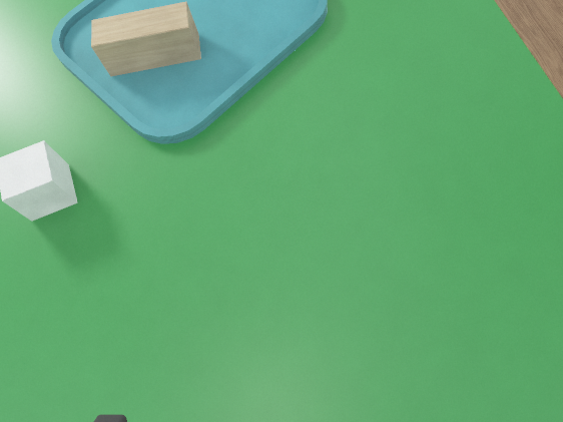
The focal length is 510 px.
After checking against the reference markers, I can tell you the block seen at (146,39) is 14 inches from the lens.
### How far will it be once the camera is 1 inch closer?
13 inches.

